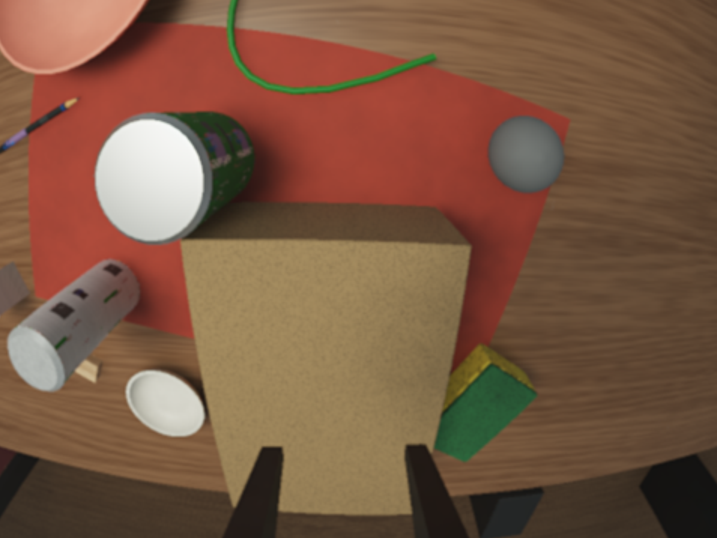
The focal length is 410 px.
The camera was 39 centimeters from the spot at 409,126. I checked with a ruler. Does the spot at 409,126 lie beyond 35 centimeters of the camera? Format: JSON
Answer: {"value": true}
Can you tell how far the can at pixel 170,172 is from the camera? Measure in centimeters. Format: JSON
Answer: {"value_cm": 26}
